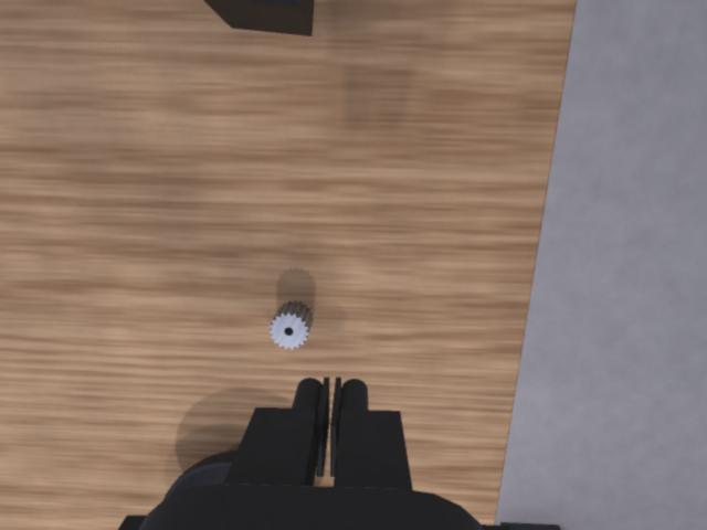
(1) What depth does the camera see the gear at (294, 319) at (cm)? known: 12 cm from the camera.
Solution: 12
